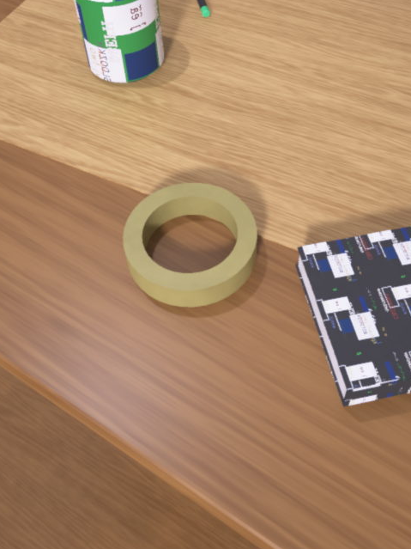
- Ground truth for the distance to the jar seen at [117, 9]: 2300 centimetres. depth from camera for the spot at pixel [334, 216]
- Approximately 54.9 centimetres.
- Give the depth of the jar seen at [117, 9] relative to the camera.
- About 57.7 centimetres, going by the photo. Is 2300 centimetres a typo?
